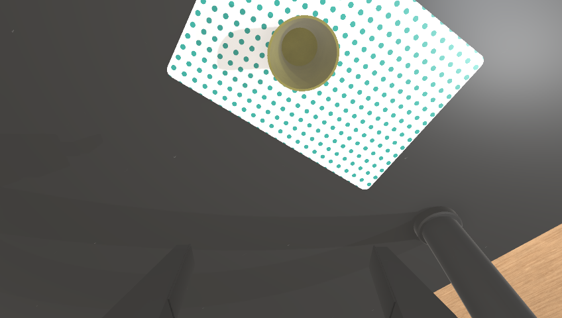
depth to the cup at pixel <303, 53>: 17.6 inches
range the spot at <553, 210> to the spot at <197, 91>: 29.1 inches
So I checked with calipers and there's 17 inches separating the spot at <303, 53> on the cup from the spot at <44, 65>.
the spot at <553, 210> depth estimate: 23.3 inches
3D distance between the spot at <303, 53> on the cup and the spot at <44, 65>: 17 inches
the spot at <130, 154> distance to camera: 21.5 inches
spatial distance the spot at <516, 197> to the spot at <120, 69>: 31.2 inches
